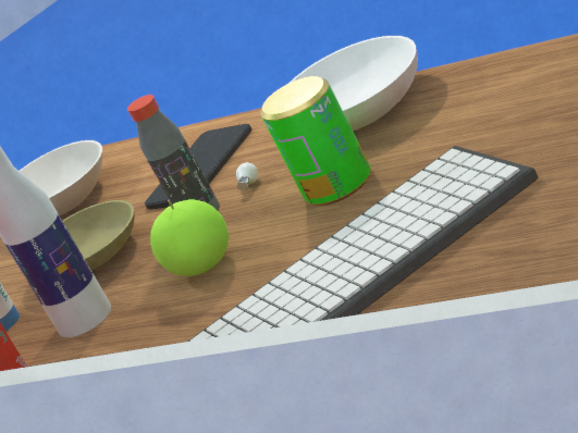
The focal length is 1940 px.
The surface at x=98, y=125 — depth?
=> 4779 millimetres
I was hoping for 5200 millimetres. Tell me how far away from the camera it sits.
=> 4779 millimetres
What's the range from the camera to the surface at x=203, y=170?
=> 2117 millimetres
